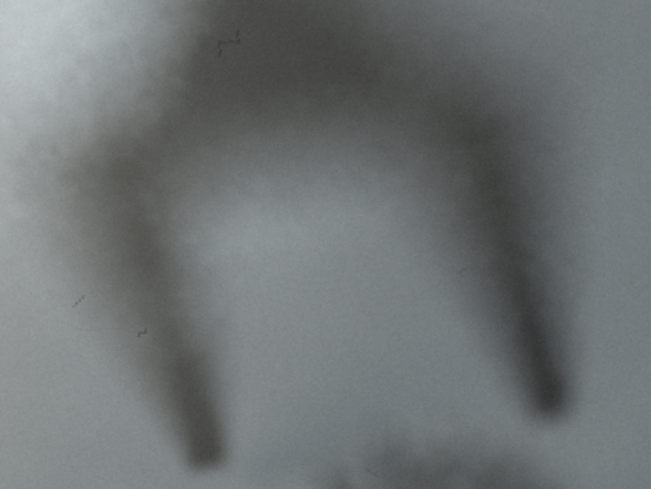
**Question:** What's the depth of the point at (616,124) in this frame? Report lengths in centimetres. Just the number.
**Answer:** 12.8

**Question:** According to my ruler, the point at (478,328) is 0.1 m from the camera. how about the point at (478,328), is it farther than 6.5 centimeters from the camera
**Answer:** Yes.

